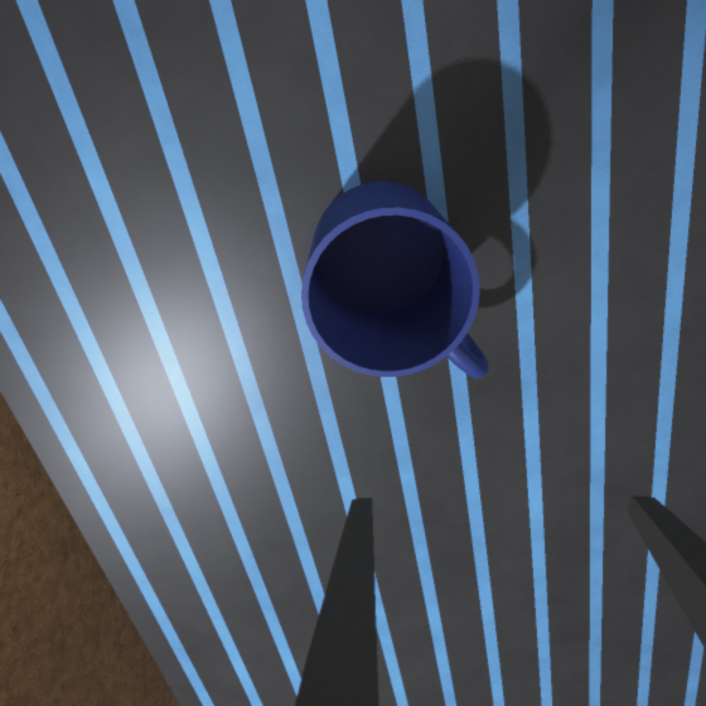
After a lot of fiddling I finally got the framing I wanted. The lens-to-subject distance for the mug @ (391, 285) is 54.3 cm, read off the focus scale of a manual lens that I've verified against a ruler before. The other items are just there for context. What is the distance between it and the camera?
54.3 cm
